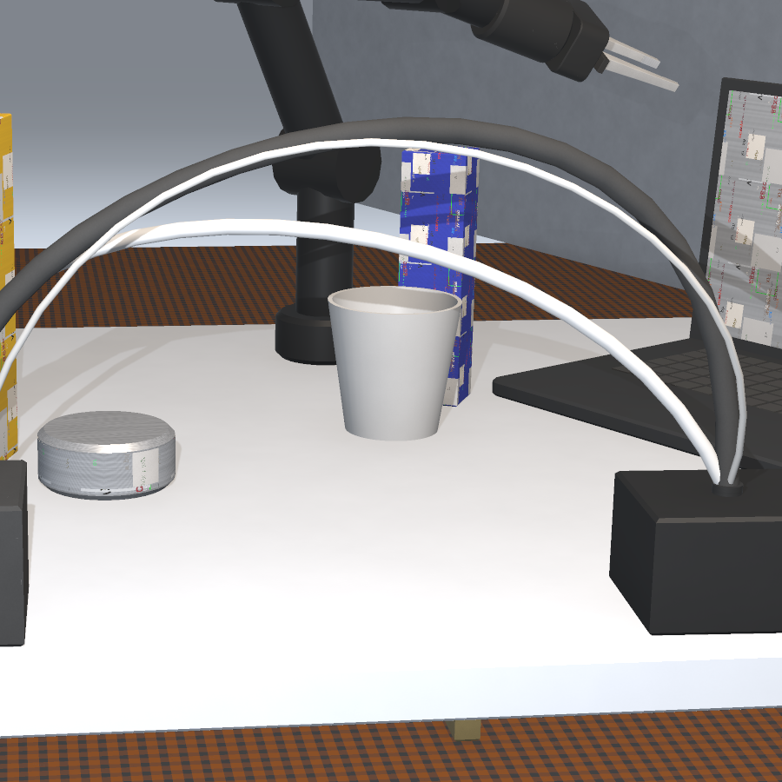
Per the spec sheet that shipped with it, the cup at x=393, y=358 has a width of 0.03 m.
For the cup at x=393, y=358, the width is 0.03 m.
